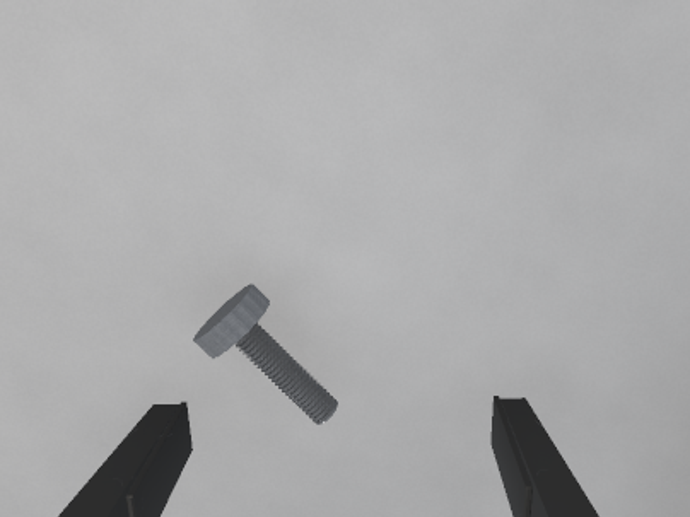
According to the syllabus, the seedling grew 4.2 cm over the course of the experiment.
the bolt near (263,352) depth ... 13.8 cm
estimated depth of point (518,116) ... 12.8 cm
